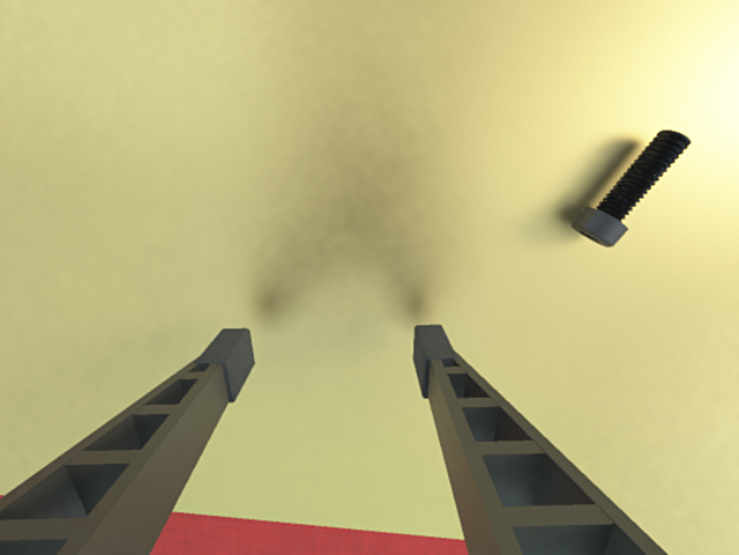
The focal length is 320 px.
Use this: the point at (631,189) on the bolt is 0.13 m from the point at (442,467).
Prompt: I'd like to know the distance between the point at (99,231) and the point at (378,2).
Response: 0.11 m

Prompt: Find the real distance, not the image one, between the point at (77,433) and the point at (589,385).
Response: Straight line: 0.215 m.

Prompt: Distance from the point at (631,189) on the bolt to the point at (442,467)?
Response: Straight line: 0.13 m.

